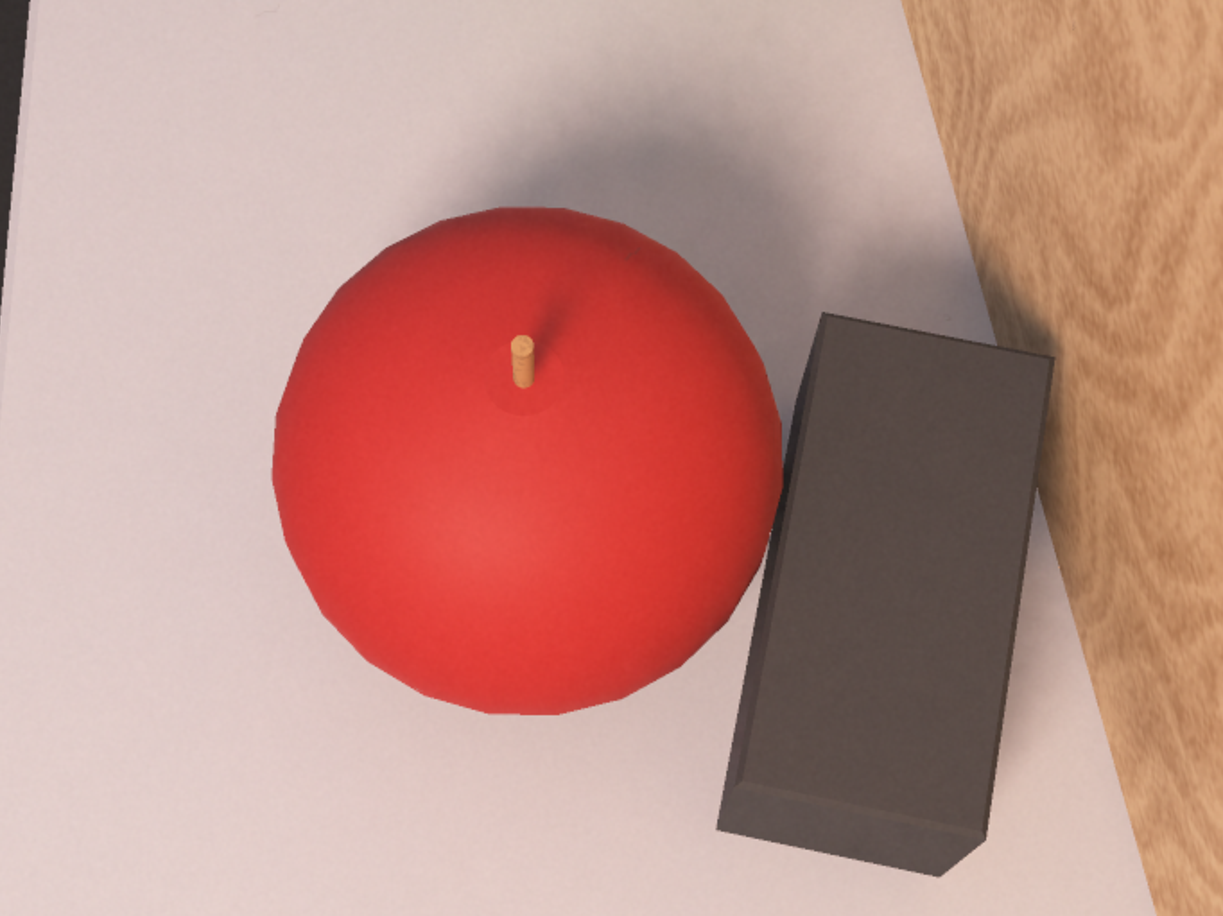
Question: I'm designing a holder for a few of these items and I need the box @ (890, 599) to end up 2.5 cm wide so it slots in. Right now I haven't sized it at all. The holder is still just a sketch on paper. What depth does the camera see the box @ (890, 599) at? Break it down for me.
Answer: True size ≈ 3.1 cm
Edges: (765, 573), (1015, 619)
Apparent size = √((1015 − 765)² + (619 − 573)²) = 254 px
Focal length ≈ 2130 px
Distance = focal length × true size / apparent size = 2130 × 3.1 / 254 = 26.0 cm
